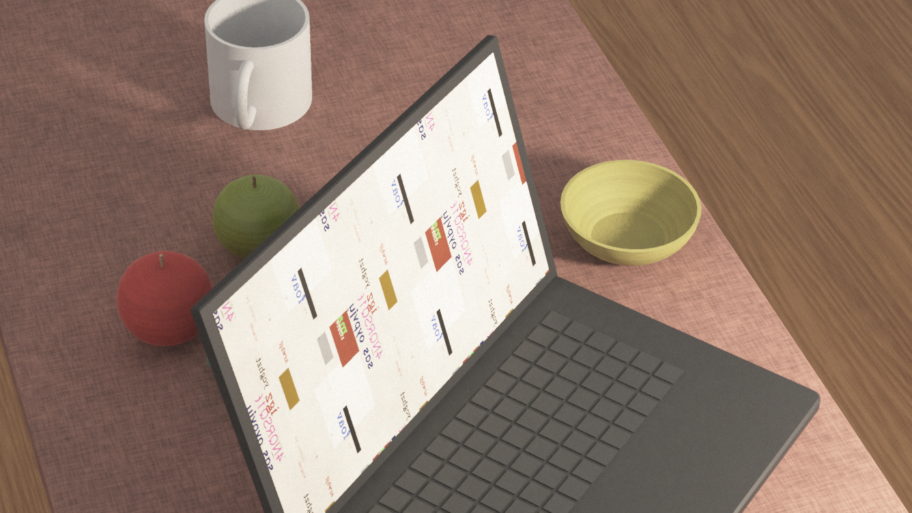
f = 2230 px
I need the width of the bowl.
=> 0.11 m
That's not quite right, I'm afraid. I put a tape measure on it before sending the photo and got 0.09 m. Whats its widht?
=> 0.09 m
